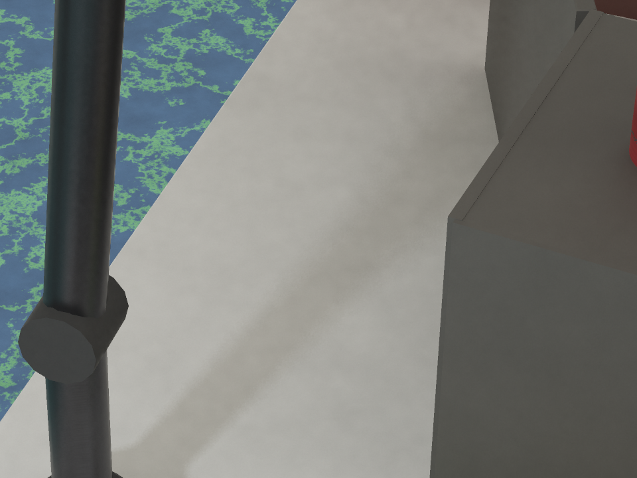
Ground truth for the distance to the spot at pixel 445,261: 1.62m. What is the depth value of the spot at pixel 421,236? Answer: The depth is 2.16m.
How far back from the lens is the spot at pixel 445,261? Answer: That's 1.62m.
